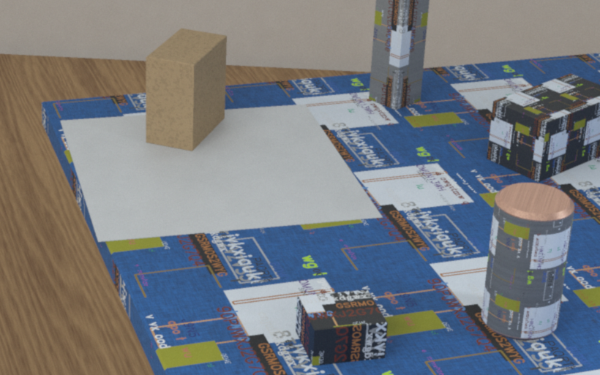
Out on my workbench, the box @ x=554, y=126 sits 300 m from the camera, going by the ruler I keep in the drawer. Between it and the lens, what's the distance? That 300 m doesn't fit this picture. I'd estimate 1.54 m.
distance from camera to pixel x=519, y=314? 1.27 m or so.
